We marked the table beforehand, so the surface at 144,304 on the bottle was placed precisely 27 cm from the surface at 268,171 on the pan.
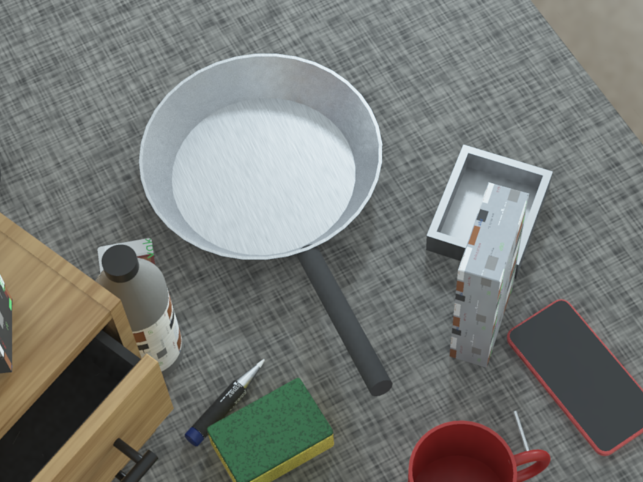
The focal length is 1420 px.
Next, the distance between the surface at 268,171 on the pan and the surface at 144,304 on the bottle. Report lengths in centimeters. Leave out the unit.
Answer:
27
